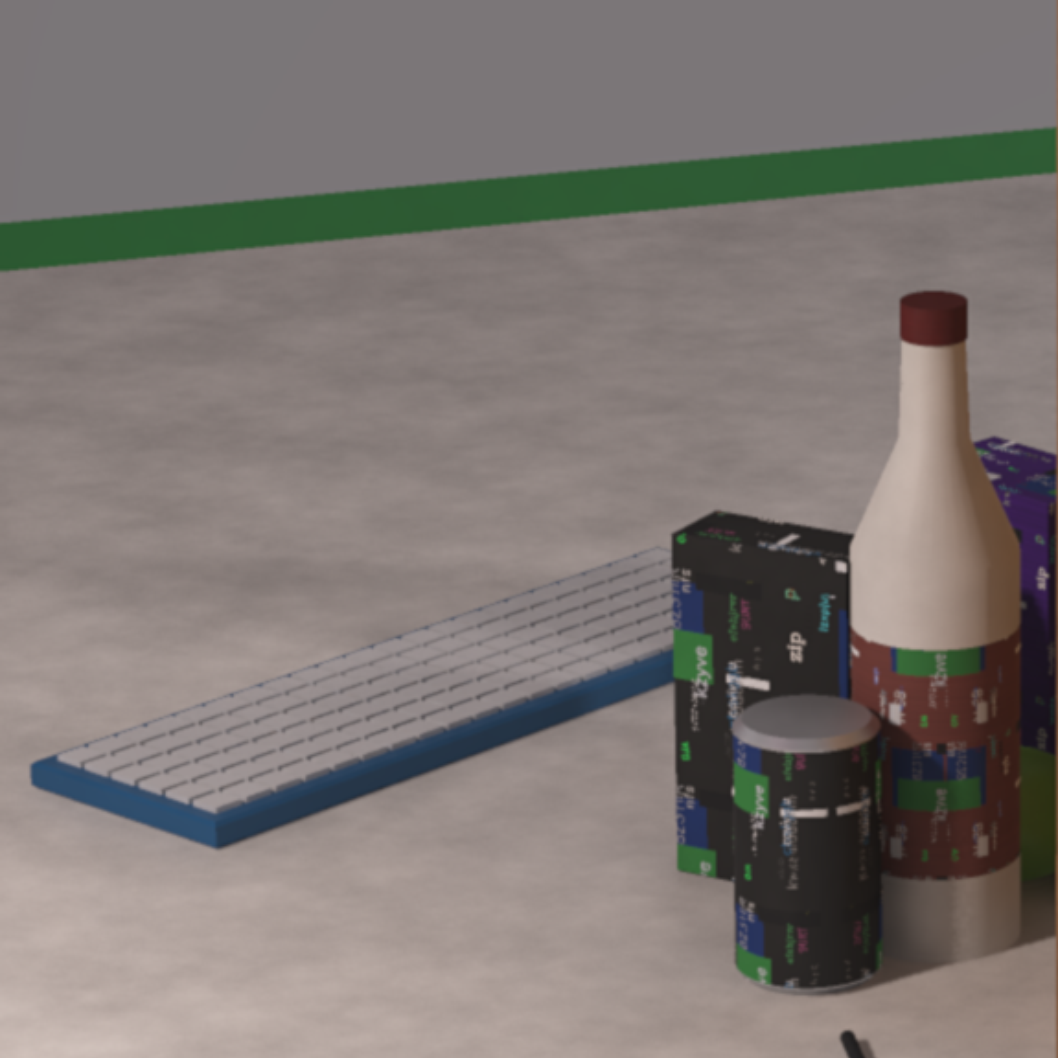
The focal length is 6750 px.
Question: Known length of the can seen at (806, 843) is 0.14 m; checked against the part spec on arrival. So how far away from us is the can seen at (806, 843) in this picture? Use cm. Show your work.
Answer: True size ≈ 14.0 cm (given)
Endpoints: (806, 696), (808, 994)
Size in pixels = √((808 - 806)² + (994 - 696)²) = 298 px
Depth = focal length × true size / size in pixels = 6750 × 14.0 / 298 = 317.1 cm
